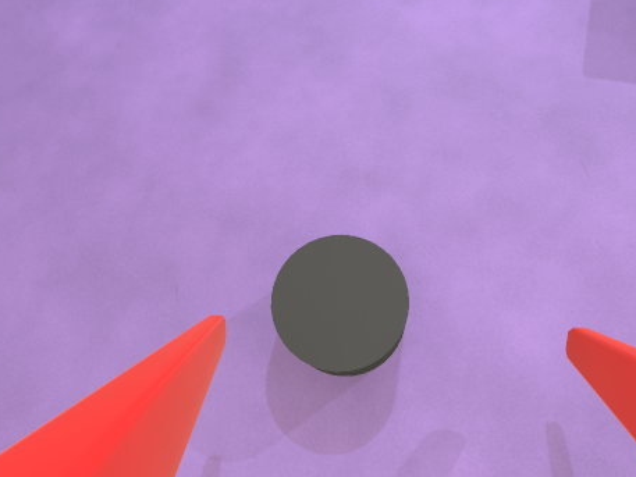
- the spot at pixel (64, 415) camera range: 7.1 cm
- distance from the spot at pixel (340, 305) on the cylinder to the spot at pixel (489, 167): 8.6 cm
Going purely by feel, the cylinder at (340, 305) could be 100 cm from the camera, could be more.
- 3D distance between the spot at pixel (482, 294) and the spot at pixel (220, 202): 10.9 cm
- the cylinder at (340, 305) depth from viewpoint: 14.9 cm
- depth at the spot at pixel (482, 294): 16.7 cm
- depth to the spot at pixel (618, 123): 18.3 cm
